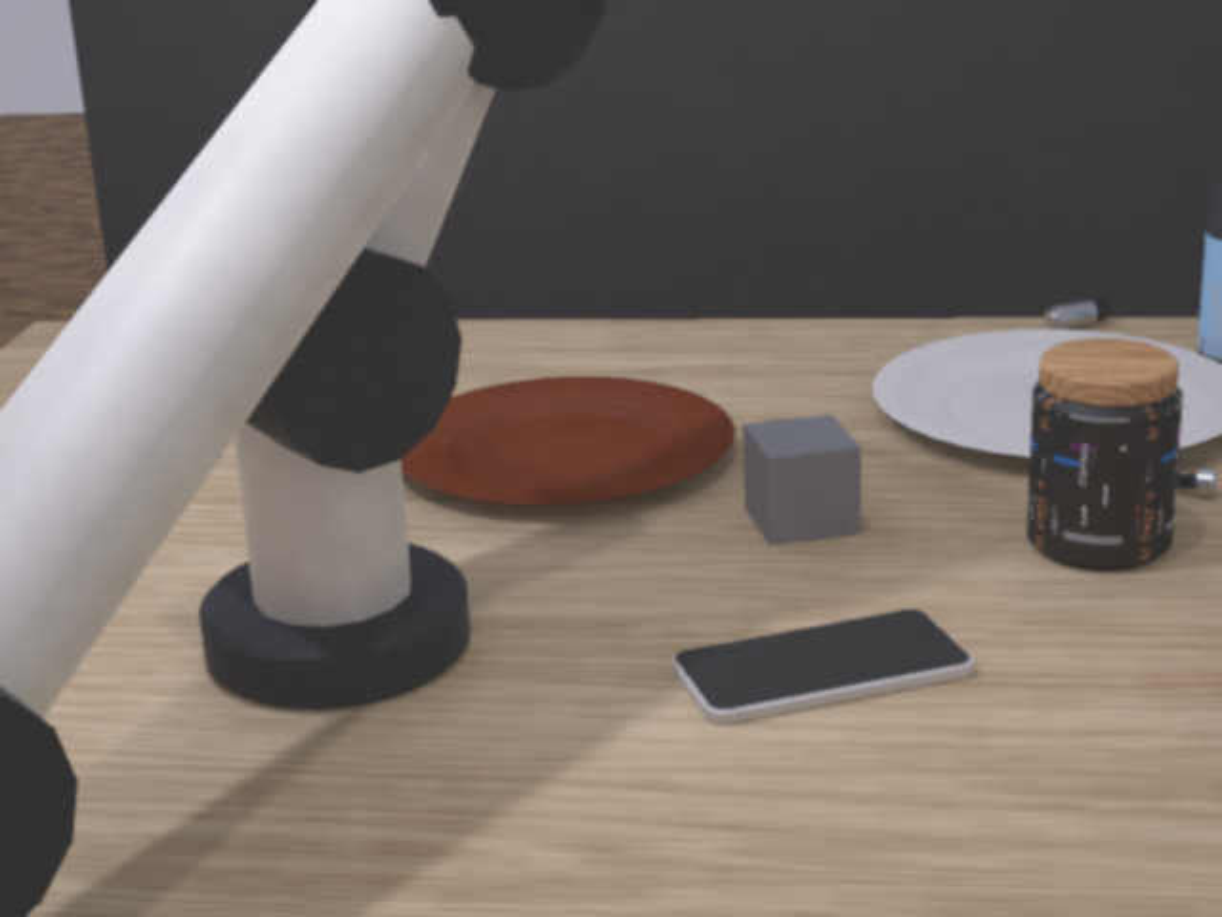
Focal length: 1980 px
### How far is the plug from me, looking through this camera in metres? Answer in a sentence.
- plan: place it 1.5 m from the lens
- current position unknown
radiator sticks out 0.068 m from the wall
It's 1.506 m away.

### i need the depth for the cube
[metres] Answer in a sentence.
That's 1.168 m.

